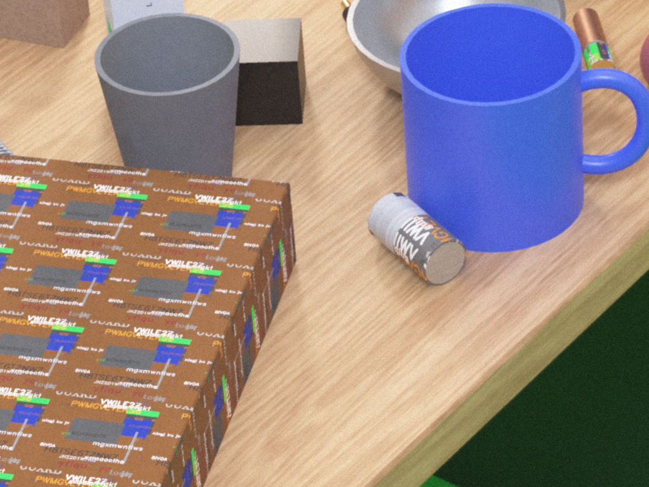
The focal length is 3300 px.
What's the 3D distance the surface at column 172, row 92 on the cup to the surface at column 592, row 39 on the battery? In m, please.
0.26
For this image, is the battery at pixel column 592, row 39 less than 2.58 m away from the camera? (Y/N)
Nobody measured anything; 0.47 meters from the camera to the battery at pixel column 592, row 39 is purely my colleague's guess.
Y
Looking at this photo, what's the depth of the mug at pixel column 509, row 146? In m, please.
1.61
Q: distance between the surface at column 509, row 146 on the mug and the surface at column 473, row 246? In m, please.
0.06
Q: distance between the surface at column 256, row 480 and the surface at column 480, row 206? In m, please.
0.2
